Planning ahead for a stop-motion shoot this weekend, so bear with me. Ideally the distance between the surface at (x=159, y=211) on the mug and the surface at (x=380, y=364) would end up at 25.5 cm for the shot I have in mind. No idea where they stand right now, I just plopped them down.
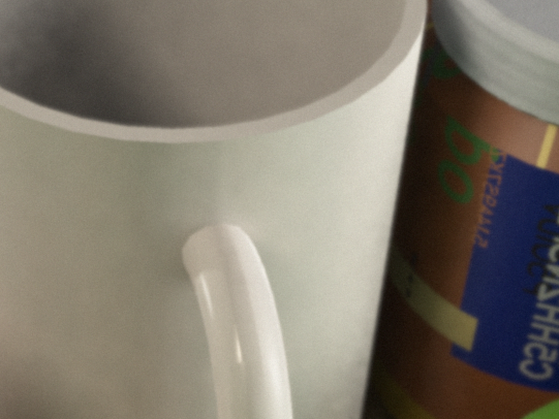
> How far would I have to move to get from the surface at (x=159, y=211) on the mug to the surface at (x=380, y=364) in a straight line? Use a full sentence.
From the surface at (x=159, y=211) on the mug to the surface at (x=380, y=364) it is 10.2 cm.
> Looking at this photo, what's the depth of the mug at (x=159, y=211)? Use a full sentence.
The mug at (x=159, y=211) sits 22 cm from the camera.
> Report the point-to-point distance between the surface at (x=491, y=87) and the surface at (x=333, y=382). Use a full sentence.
The vector from the surface at (x=491, y=87) to the surface at (x=333, y=382) has a length of 5.5 cm.
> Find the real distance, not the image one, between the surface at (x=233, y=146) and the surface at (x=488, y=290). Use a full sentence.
The surface at (x=233, y=146) and the surface at (x=488, y=290) are 7.6 cm apart.
